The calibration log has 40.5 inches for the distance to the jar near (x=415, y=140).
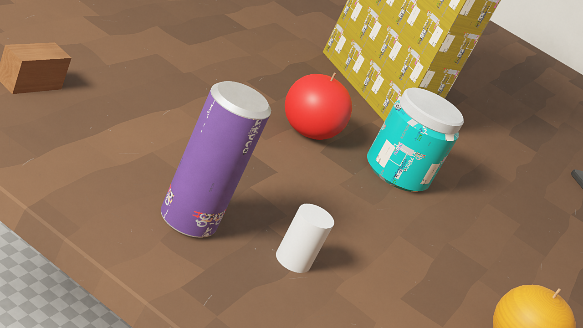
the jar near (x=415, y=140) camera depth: 40.5 inches
